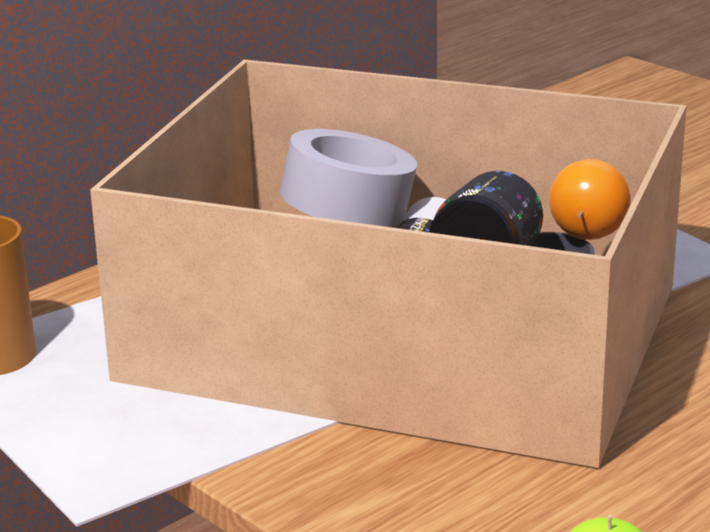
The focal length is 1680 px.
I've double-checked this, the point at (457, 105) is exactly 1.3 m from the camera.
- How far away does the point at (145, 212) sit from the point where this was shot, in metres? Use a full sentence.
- The camera is separated from the point at (145, 212) by 1.12 m.
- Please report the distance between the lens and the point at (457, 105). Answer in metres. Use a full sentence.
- The point at (457, 105) sits 1.3 m from the camera.
